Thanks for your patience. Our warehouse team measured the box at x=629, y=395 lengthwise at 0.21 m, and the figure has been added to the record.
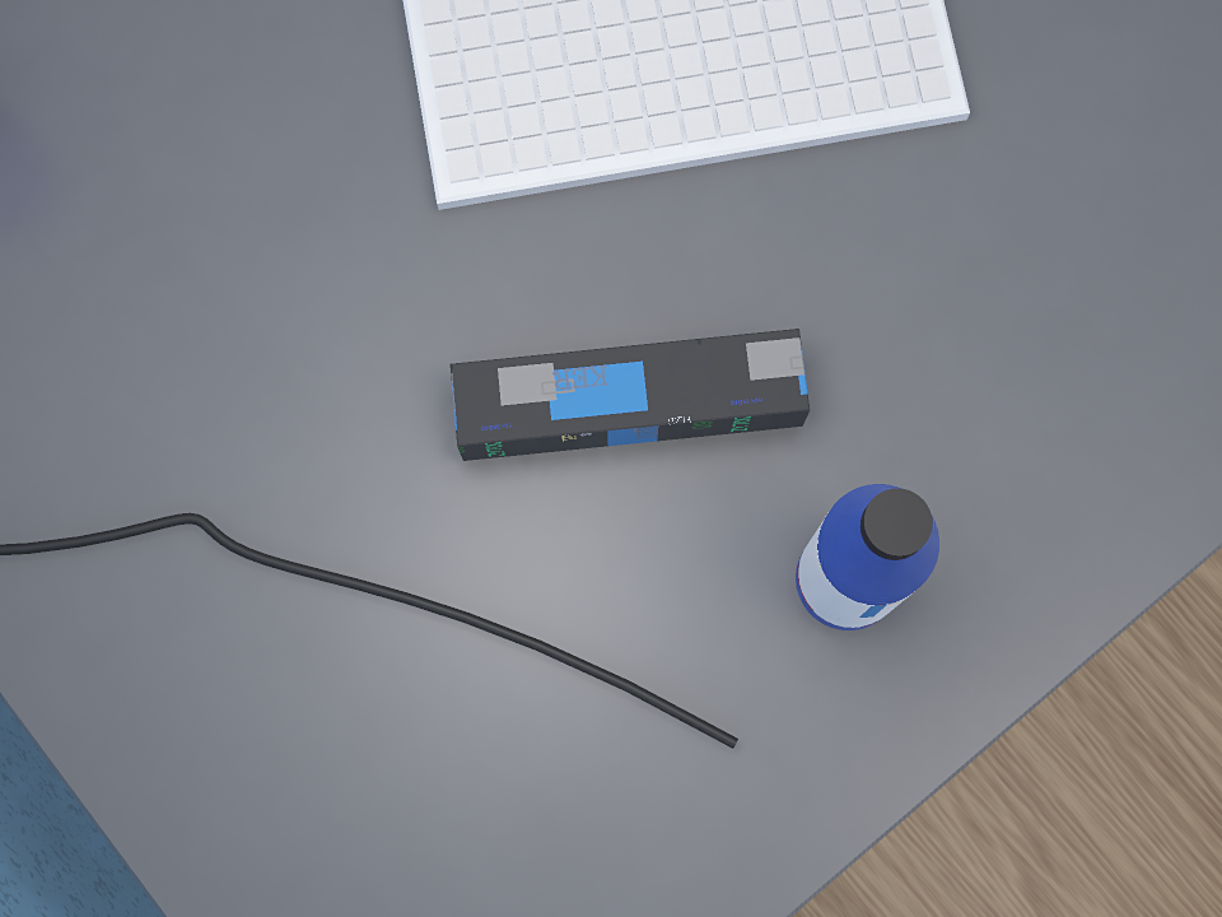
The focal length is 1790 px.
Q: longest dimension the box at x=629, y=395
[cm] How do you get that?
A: Actual size ≈ 21.0 cm (your figure)
There's nothing to calculate: the length is 21.0 cm.
